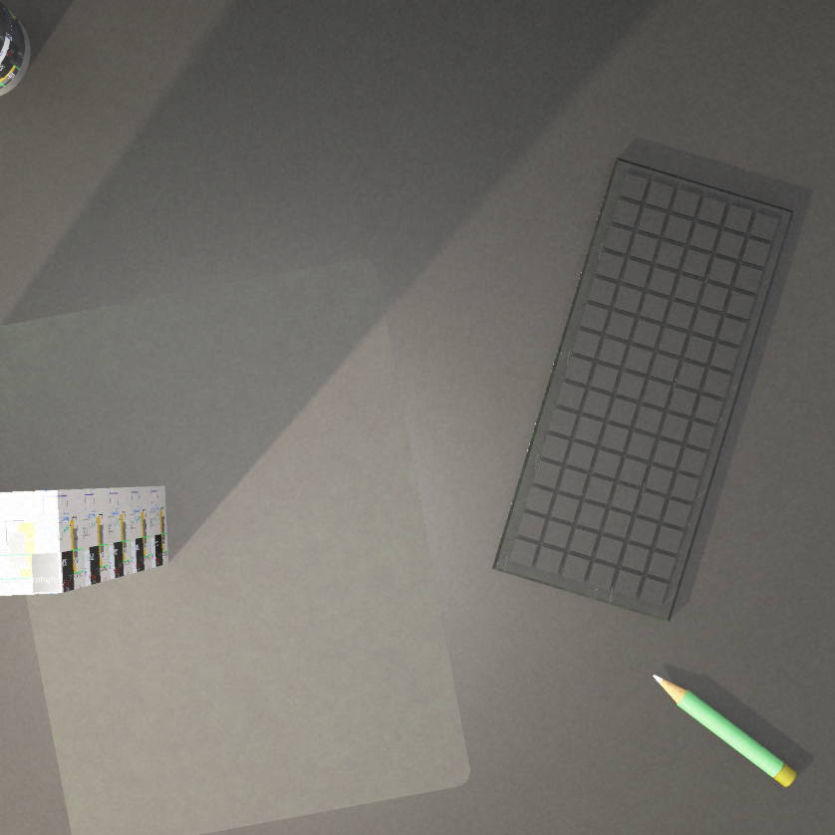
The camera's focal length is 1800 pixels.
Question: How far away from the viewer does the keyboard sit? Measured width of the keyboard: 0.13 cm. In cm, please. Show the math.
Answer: 0.13 cm can't be right, so I'll go by the picture.
Actual size ~ 12.9 cm
Opposite edges: (554, 363), (730, 416)
Size in pixels = sqrt((730 - 554)**2 + (416 - 363)**2) = 184 px
Distance = focal length * actual size / size in pixels = 1800 * 12.9 / 184 = 126.2 cm
